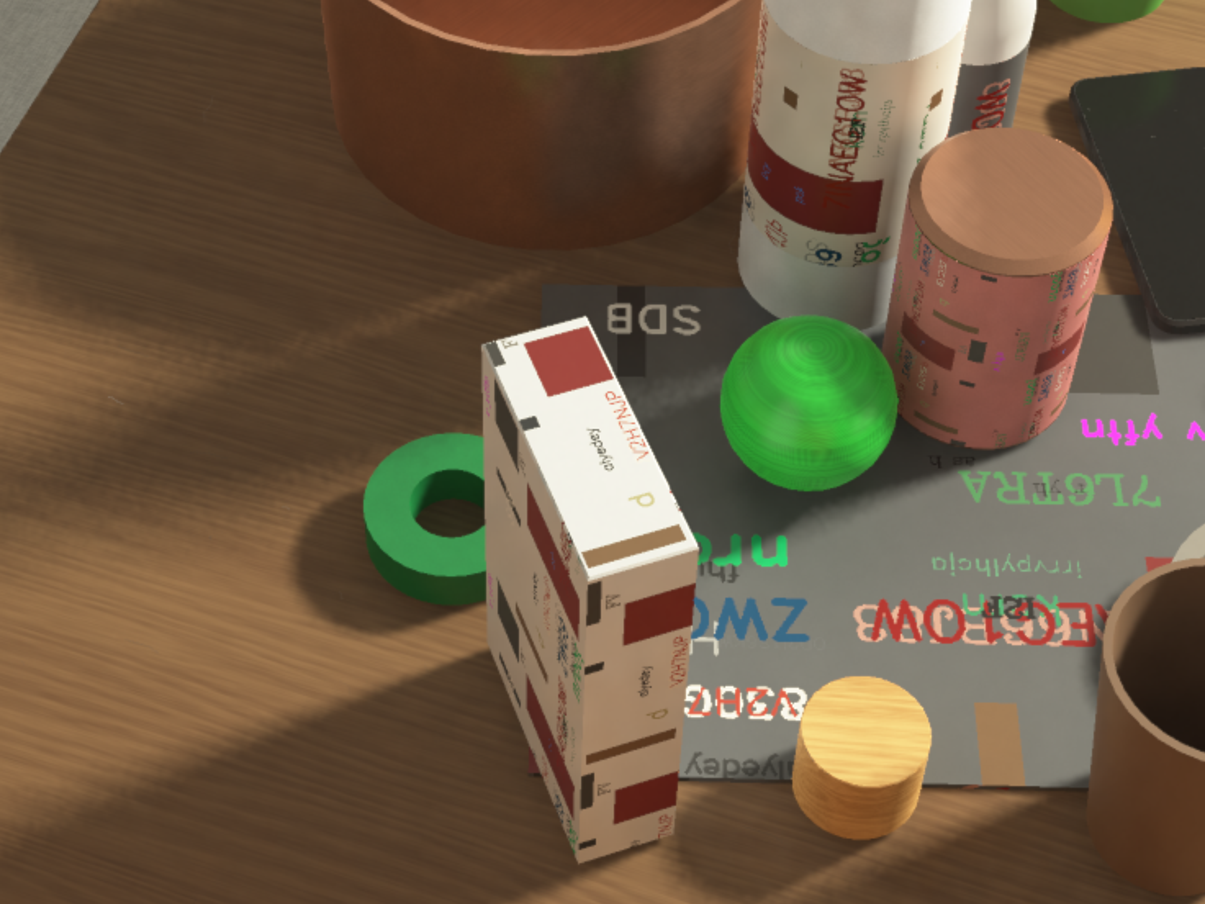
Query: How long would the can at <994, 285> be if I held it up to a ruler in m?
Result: The true length of the can at <994, 285>, not its pixel size, is 0.125 metres.
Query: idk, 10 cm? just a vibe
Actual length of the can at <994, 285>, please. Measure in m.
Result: The overall length of the can at <994, 285> works out to 0.125 metres.
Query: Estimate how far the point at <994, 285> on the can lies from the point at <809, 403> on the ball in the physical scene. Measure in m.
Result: Taking depth into account, the point at <809, 403> on the ball and the point at <994, 285> on the can are 0.079 metres apart.
